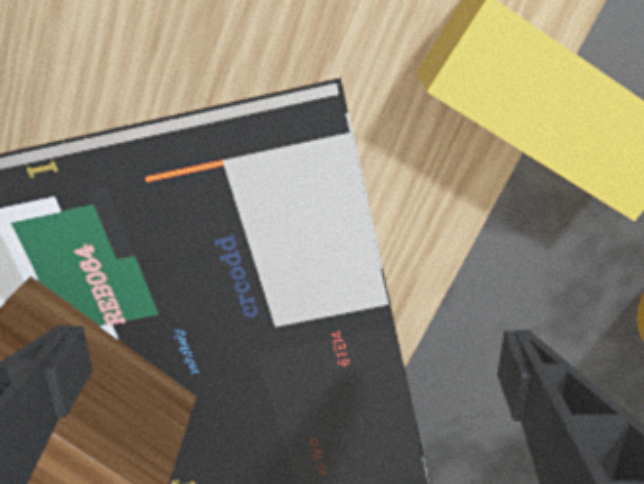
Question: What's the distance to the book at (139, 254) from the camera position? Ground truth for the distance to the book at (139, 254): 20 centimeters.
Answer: No need to estimate: it's 20 centimeters.

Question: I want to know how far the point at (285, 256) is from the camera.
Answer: Depth: 19.9 centimeters.

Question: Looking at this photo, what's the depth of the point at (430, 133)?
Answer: The camera is 20.9 centimeters from the point at (430, 133).

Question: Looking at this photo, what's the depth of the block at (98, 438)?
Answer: It's 18 centimeters away.

